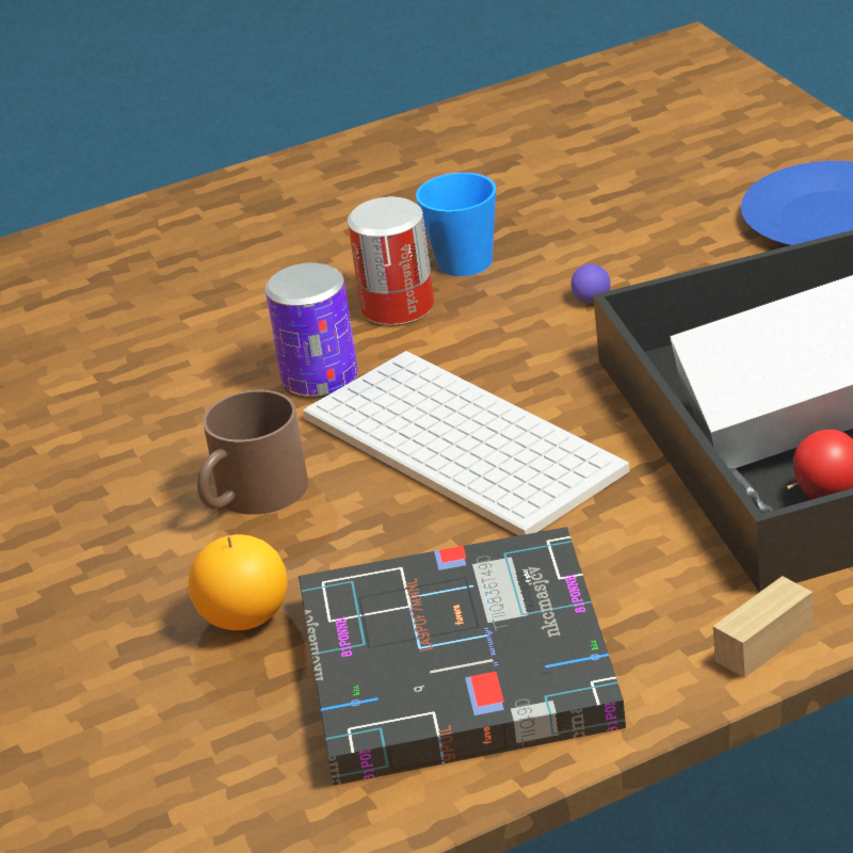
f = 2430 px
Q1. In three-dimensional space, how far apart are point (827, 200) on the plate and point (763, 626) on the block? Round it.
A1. Roughly 0.8 m.

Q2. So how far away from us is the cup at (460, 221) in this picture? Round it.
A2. Roughly 2.4 m.

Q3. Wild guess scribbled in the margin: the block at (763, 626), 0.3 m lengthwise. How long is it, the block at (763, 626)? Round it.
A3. Roughly 0.1 m.

